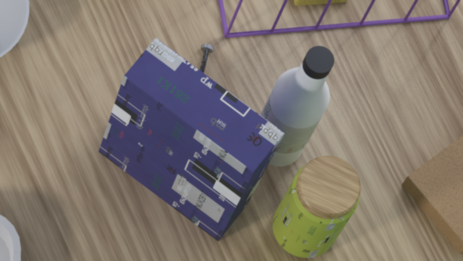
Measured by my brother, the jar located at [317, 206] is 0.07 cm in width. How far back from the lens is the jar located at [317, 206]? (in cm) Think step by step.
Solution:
0.07 cm can't be right, so I'll go by the picture.
Physical size ≈ 7.2 cm
Opposite edges: (287, 189), (346, 223)
Size in the image = √((346 - 287)² + (223 - 189)²) = 68 px
Focal length ≈ 2430 px
Distance from the camera = focal length · physical size / size in the image = 2430 · 7.2 / 68 = 257.3 cm
